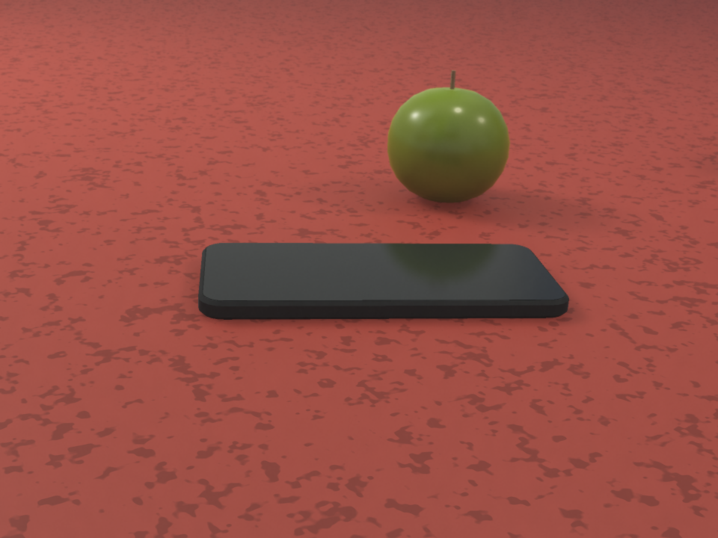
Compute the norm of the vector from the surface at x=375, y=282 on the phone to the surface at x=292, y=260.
1.7 inches
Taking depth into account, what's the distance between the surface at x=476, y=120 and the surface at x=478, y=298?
6.2 inches
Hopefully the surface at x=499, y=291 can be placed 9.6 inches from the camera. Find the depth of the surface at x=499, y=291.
17.2 inches
